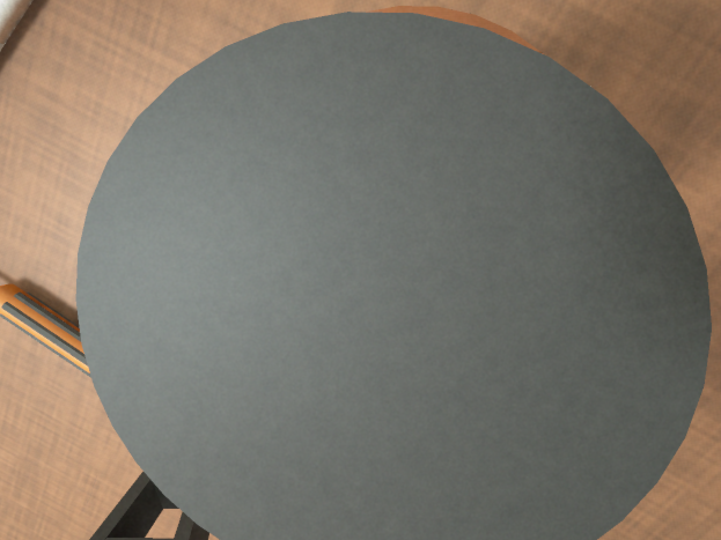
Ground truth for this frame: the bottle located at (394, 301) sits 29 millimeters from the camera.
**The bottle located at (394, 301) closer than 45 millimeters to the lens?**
Yes.

